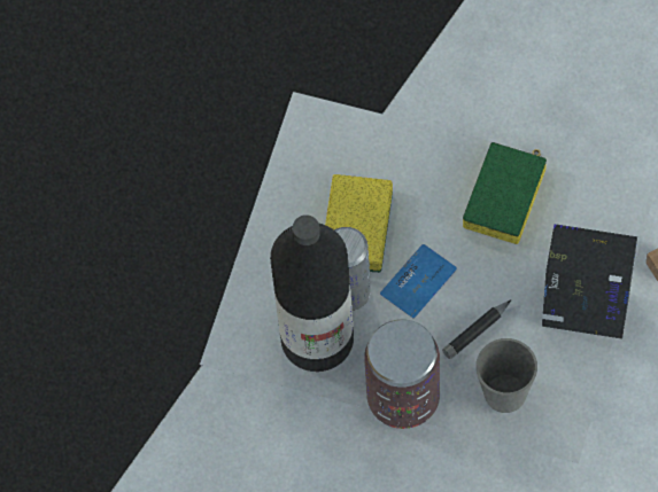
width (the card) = 0.05 meters
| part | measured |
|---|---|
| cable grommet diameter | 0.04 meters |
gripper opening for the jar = 0.08 meters
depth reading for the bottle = 3.3 meters
